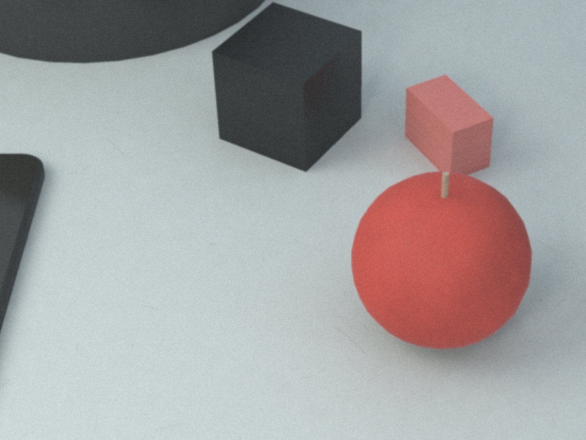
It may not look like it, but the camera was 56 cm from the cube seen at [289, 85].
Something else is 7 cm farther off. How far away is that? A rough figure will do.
63 cm
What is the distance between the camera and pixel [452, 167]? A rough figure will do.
57 cm
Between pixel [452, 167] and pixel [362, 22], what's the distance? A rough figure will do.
13 cm
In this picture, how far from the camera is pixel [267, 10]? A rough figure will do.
60 cm
